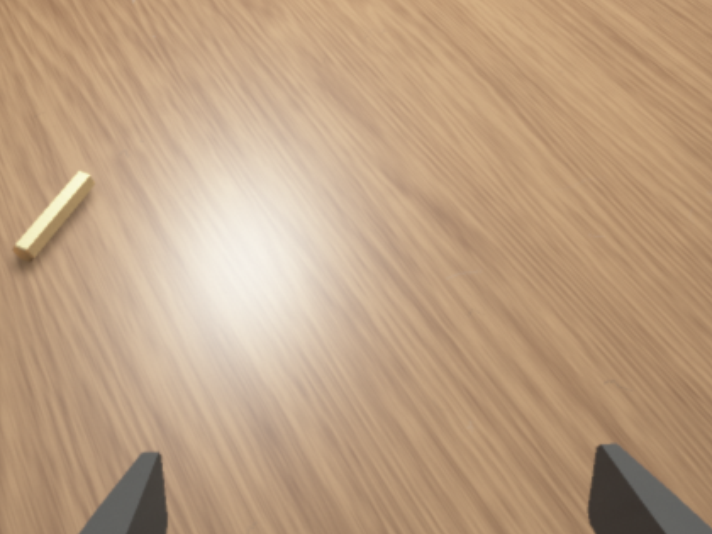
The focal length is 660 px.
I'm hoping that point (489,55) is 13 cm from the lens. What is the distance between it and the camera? 31 cm.
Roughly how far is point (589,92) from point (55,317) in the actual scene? 24.8 cm.
